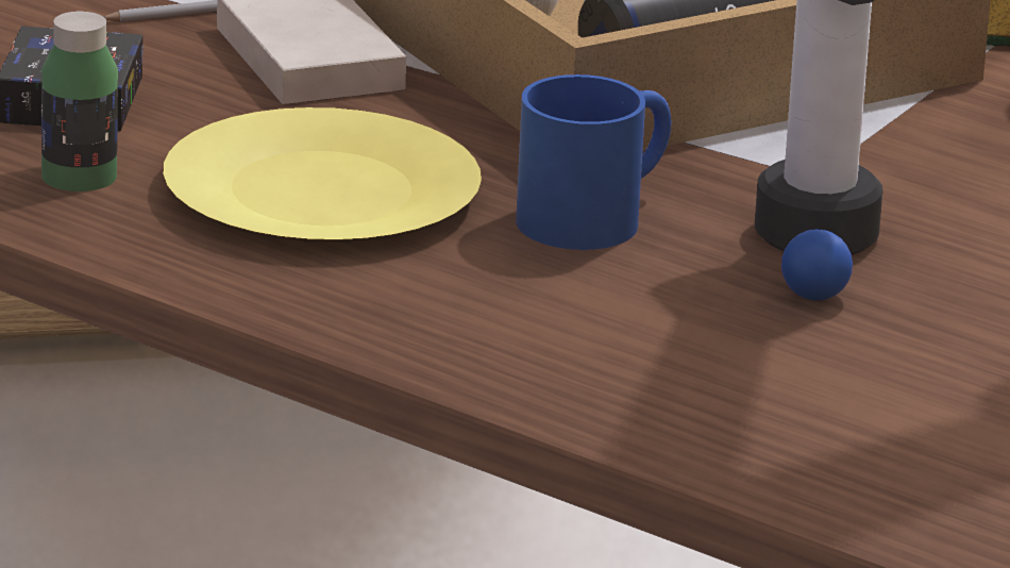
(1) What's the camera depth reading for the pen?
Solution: ~2.9 m
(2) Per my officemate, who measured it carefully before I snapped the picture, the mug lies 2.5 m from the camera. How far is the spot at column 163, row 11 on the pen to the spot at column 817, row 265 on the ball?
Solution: ~0.5 m
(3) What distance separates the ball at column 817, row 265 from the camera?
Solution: ~2.4 m
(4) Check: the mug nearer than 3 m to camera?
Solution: yes
